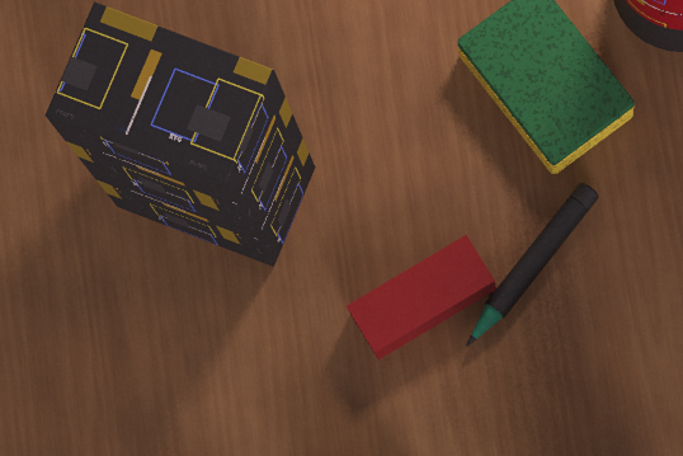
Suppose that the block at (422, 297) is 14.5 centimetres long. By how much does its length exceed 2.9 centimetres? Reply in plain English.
Going by the figure you gave, it's 11.6 centimetres.
